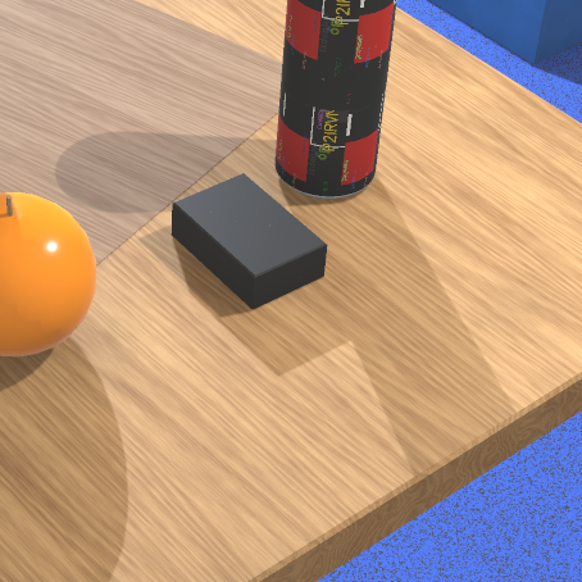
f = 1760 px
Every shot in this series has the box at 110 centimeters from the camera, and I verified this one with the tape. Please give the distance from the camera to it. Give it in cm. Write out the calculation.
Distance = 110.0 cm (given)
So the depth is 110.0 cm.
